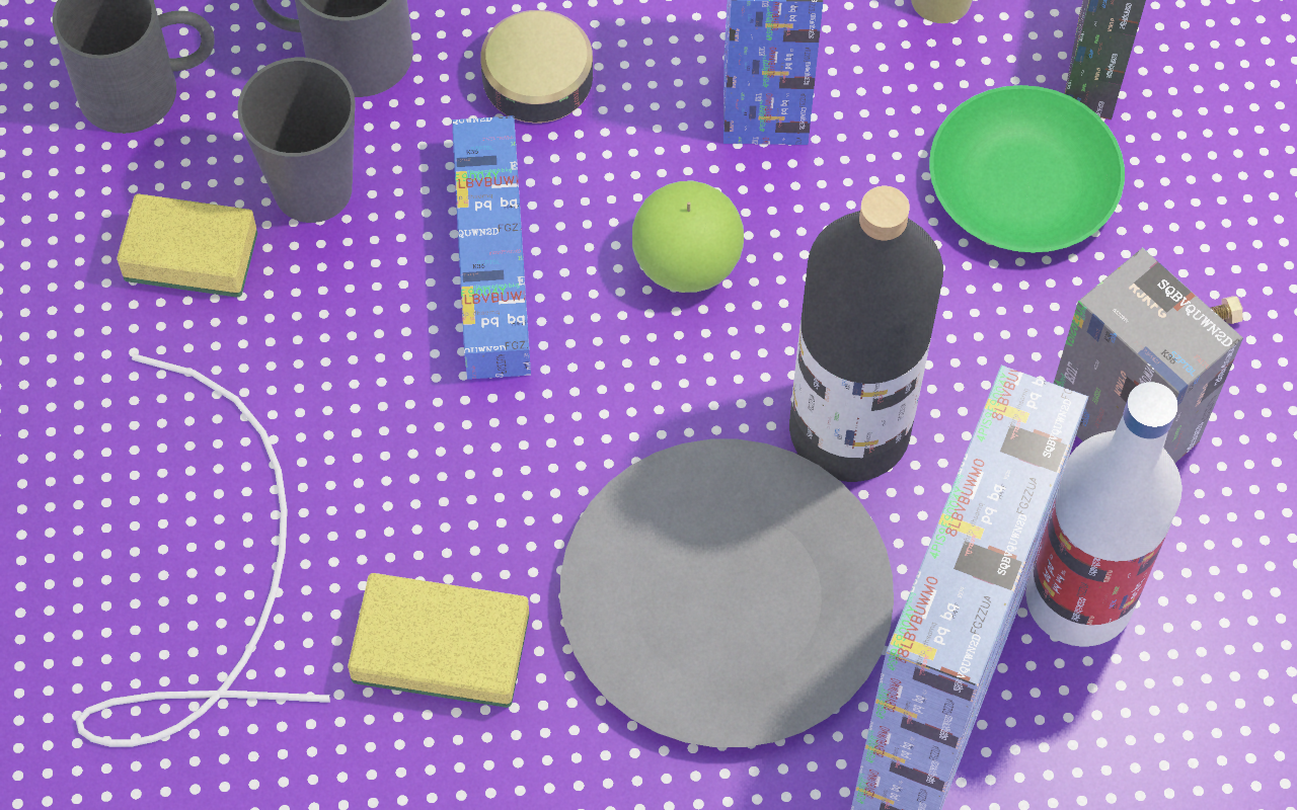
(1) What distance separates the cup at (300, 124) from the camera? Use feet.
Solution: Around 6.7 feet.
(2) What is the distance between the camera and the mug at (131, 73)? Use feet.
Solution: Around 6.6 feet.
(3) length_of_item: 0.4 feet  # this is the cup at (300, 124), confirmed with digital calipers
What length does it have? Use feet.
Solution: 0.4 feet.
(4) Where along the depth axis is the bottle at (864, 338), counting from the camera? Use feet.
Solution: Around 5.7 feet.
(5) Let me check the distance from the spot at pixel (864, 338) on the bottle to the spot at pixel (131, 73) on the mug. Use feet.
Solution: Around 2 feet.
